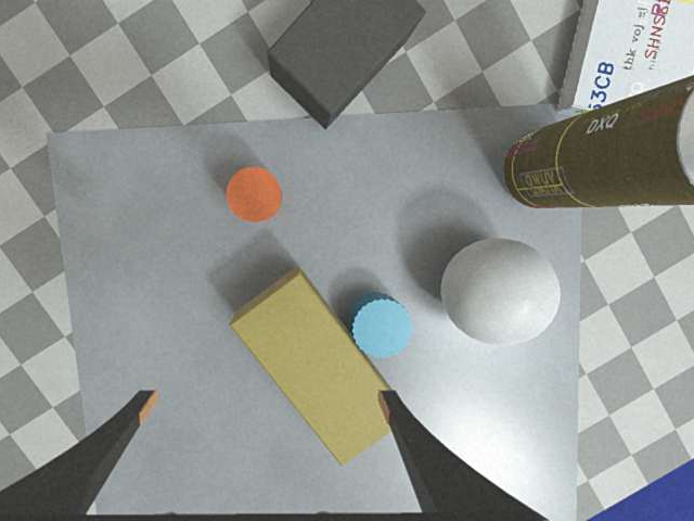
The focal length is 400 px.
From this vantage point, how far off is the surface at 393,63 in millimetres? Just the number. 275
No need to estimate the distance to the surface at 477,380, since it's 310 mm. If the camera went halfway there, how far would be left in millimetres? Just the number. 155
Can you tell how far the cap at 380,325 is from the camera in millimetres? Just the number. 270
